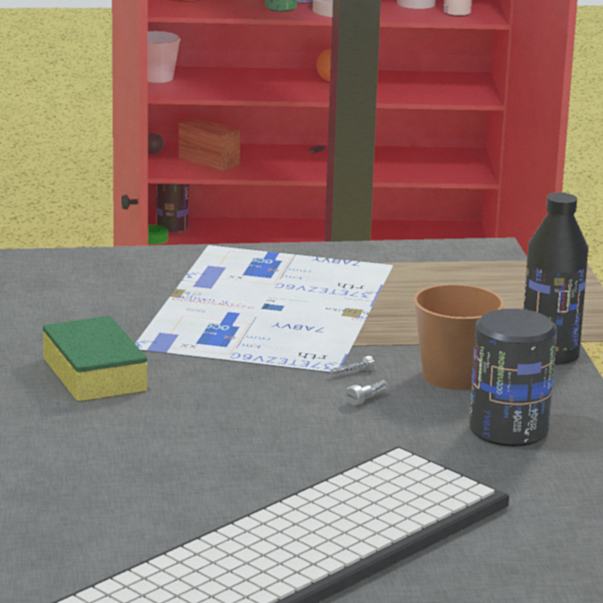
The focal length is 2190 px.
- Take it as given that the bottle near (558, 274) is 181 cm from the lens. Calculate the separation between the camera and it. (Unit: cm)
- 181 cm
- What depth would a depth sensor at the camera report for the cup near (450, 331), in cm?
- 176 cm
